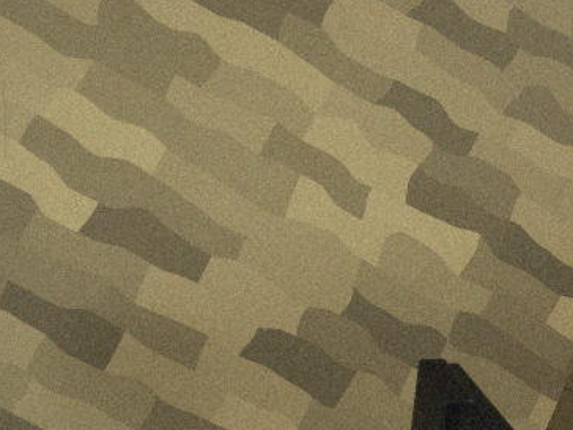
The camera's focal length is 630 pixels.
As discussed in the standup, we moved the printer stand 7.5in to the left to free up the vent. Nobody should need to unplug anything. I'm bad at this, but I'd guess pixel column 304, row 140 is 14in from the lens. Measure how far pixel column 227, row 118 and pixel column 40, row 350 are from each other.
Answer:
about 3.5in
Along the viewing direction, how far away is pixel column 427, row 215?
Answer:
about 8.6in
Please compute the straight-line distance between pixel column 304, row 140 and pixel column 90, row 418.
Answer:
about 4.2in
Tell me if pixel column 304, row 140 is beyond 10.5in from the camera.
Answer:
no
